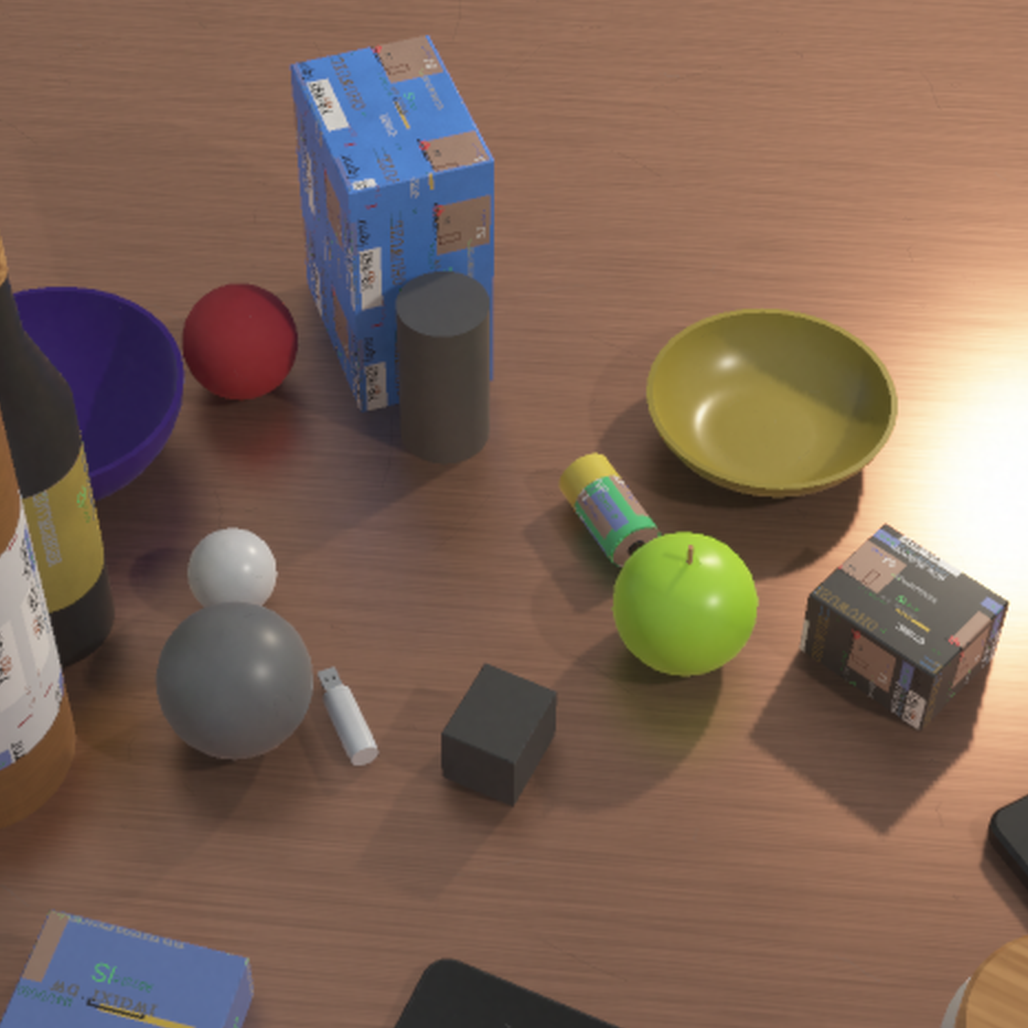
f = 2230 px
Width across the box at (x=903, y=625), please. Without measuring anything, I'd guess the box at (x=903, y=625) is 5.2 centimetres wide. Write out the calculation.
Distance from the camera ≈ 96.0 cm
Endpoints: (831, 575), (976, 674)
Size in the image = sqrt((976 - 831)^2 + (674 - 575)^2) = 176 px
Real size = distance from the camera * size in the image / focal length = 96.0 * 176 / 2230 = 7.6 cm
